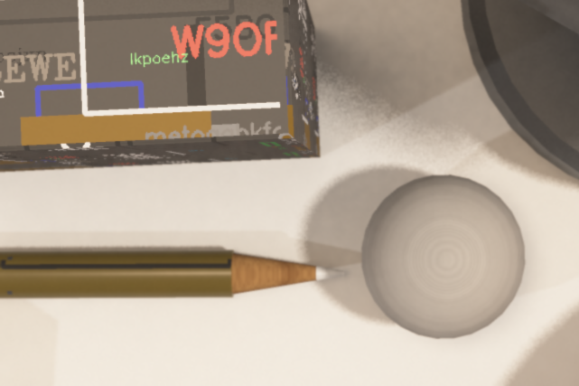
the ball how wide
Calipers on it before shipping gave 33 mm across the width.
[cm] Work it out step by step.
Physical size = 3.3 cm, as given
No estimate is needed, so the answer is 3.3 cm.
